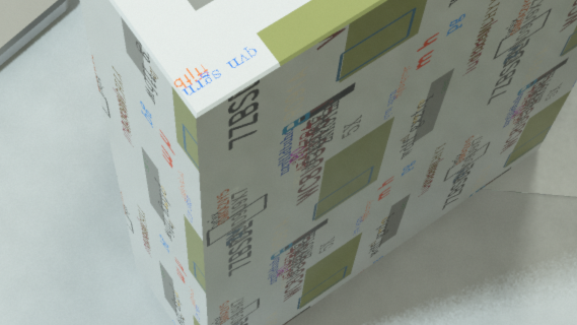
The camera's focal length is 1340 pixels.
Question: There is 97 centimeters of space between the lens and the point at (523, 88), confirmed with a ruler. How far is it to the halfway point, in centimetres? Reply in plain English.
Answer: That comes to 48.5 centimeters.

